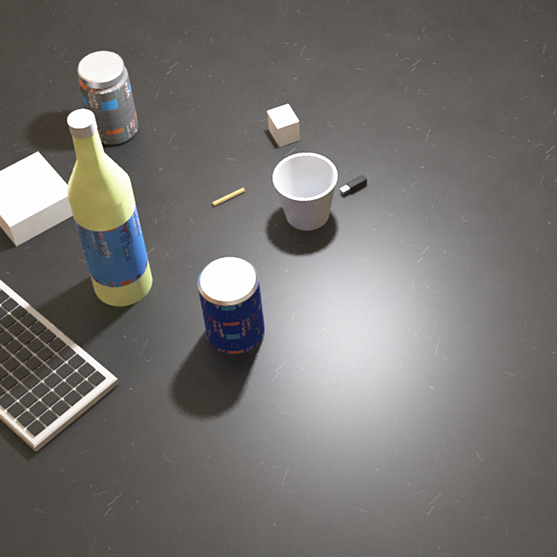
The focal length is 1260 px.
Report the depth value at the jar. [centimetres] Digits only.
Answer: 173
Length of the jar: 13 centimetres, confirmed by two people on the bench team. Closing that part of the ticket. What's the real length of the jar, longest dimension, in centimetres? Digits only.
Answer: 13
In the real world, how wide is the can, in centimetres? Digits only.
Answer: 7
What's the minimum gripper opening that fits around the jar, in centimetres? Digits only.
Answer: 7
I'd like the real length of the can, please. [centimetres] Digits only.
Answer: 12
